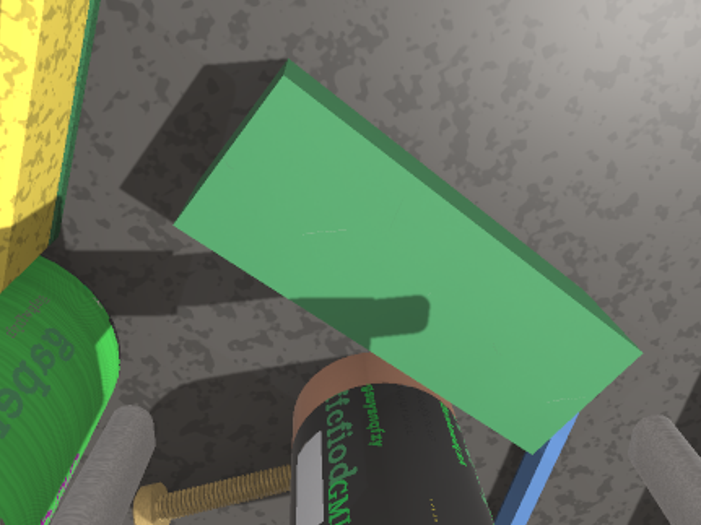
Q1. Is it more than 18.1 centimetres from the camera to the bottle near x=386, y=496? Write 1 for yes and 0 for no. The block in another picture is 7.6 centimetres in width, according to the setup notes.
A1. 0

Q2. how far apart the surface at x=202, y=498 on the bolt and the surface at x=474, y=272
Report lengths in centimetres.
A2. My estimate is 11.5 centimetres.

